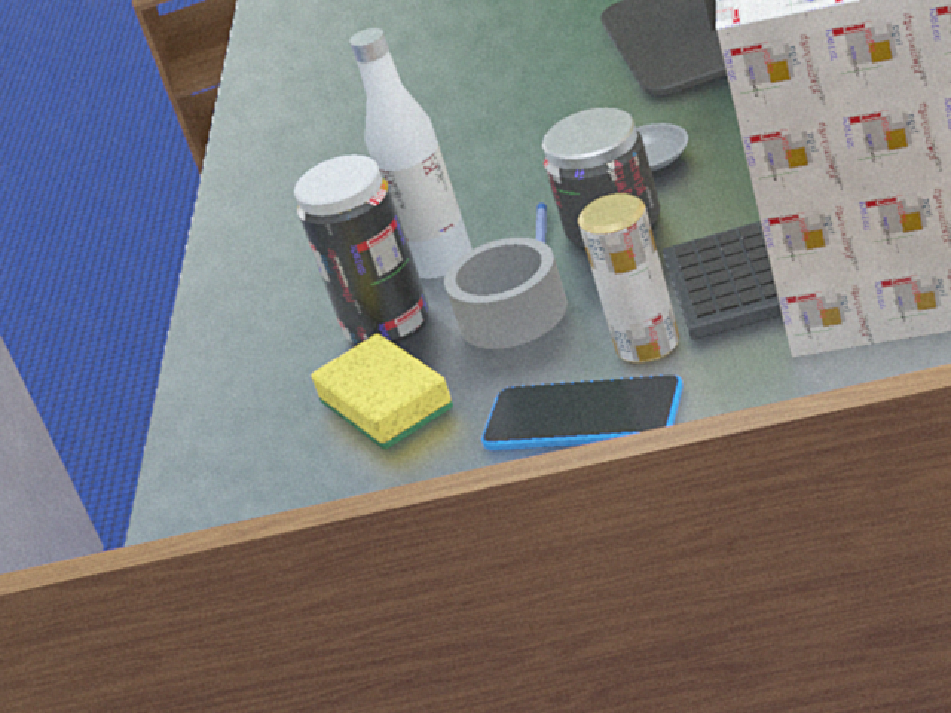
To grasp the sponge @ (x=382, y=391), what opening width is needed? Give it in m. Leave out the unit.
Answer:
0.08
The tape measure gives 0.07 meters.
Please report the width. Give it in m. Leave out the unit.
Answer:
0.07
